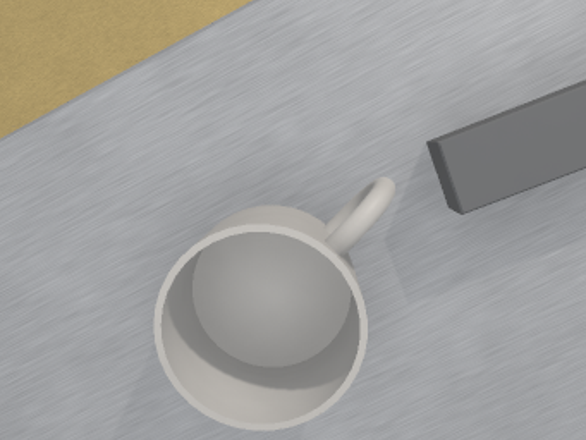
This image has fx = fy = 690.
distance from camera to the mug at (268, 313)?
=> ~35.1cm.
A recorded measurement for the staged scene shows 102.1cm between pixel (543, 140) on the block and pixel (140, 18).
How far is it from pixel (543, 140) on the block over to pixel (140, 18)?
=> 102.1cm.
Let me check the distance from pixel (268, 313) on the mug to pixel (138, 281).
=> ~6.6cm.
